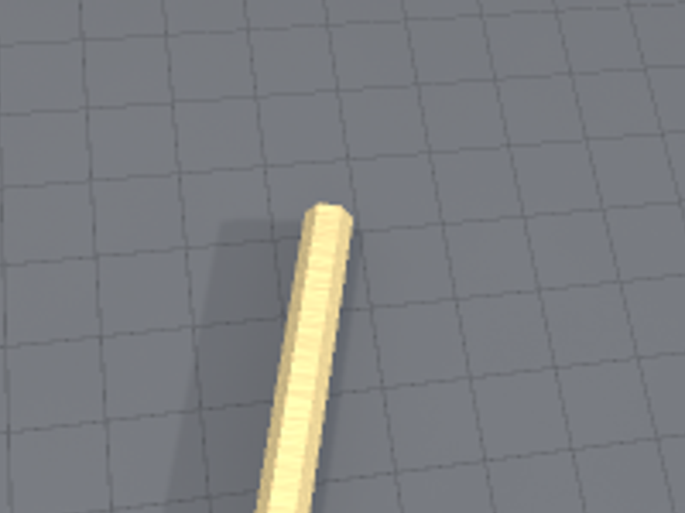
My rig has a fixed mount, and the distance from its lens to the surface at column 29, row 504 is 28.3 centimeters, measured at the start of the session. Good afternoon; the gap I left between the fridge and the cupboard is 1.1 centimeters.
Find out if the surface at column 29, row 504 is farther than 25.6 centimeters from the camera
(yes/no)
Yes.

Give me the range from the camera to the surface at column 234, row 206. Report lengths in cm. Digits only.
31.3

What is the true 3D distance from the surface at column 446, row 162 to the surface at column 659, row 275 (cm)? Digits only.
5.2

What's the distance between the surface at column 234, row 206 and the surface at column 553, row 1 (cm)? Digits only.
9

